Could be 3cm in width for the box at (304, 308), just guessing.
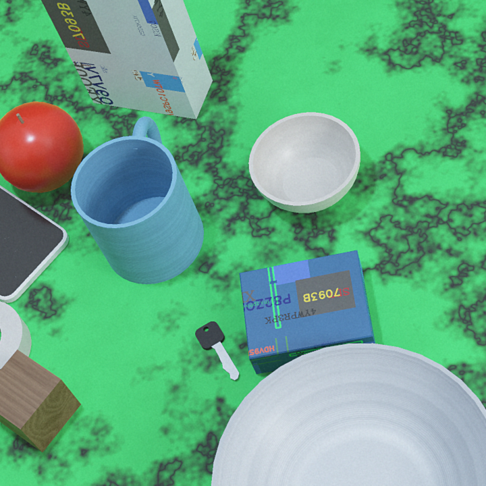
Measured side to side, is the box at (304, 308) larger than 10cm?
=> no
